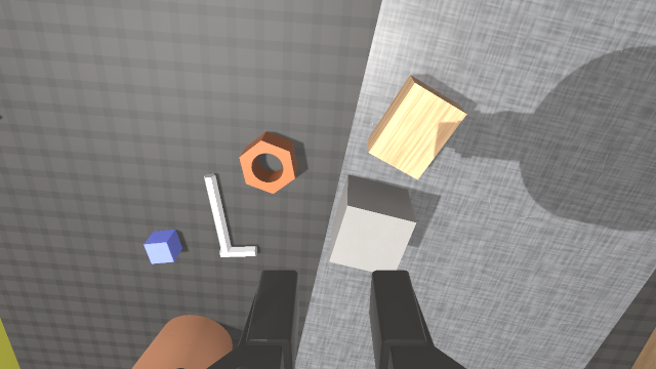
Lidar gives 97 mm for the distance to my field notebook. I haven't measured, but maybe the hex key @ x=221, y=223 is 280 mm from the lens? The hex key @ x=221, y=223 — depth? I'd estimate 291 mm.
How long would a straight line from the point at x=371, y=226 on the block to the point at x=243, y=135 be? ~101 mm
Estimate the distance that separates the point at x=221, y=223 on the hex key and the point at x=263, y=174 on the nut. Roughly 52 mm.
